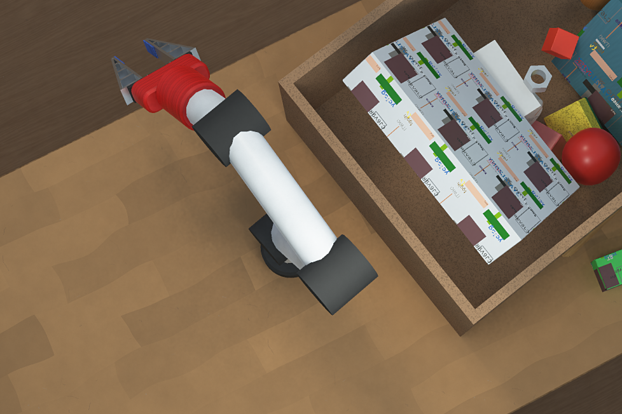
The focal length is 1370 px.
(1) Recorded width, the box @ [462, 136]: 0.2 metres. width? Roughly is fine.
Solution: The width across the box @ [462, 136] works out to 0.2 metres.
